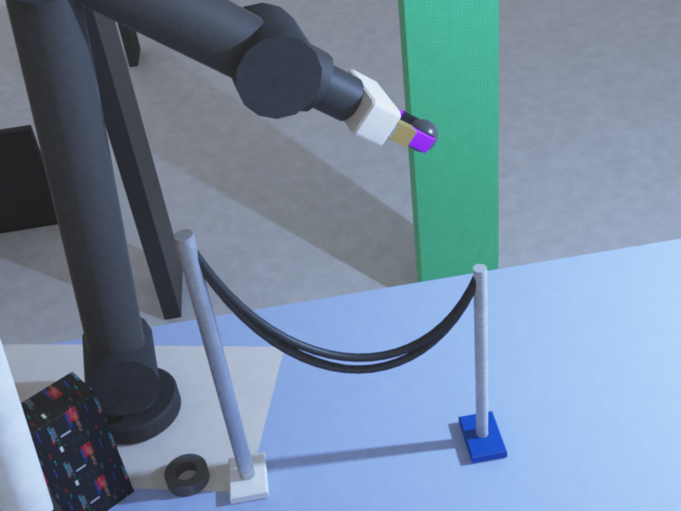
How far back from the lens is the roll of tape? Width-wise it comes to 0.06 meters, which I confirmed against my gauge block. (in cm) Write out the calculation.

Physical size: about 6.0 cm (as stated)
Edge pixels: (165, 482), (207, 468)
Apparent size = sqrt((207 - 165)^2 + (482 - 468)^2) = 44 px
Focal length: about 870 px
Depth = focal length * physical size / apparent size = 870 * 6.0 / 44 = 118.6 cm
